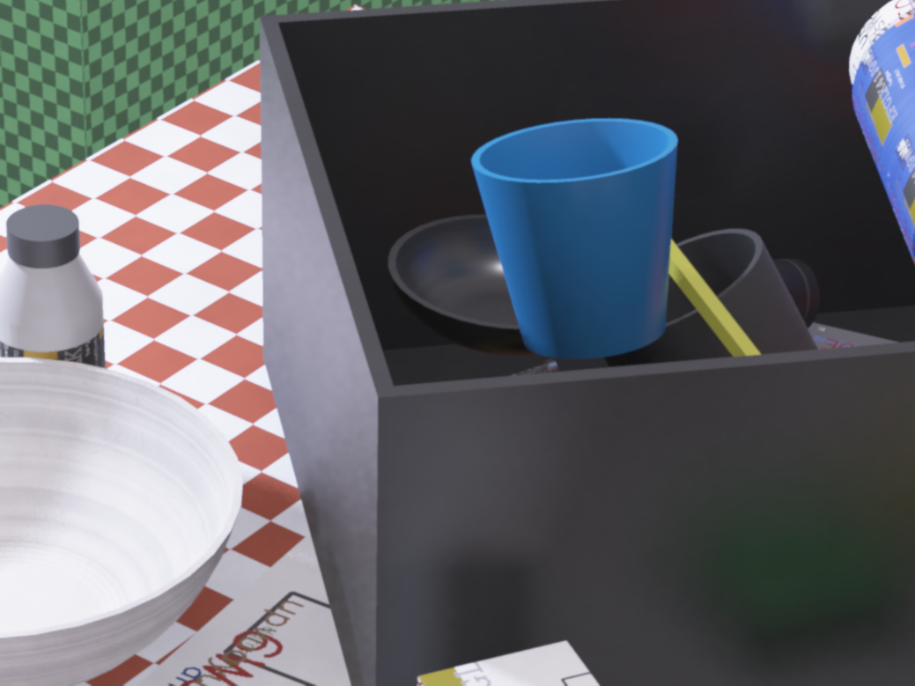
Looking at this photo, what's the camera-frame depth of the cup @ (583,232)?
Maybe 1.45 m.
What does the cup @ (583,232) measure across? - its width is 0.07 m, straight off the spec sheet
0.07 m wide.
